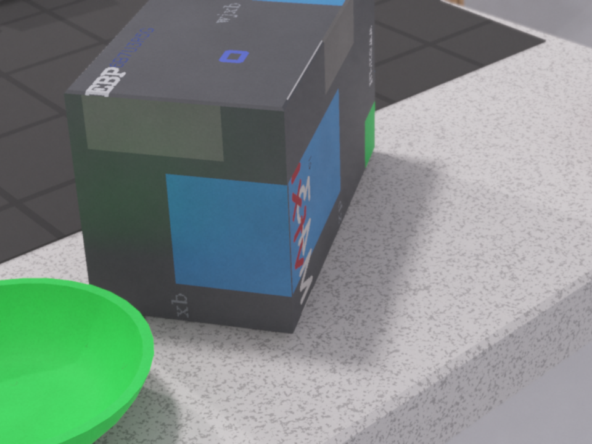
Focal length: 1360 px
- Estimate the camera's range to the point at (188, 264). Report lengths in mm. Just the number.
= 399
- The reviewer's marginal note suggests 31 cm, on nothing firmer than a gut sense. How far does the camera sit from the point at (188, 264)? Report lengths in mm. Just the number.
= 399
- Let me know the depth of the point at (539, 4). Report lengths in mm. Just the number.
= 2540
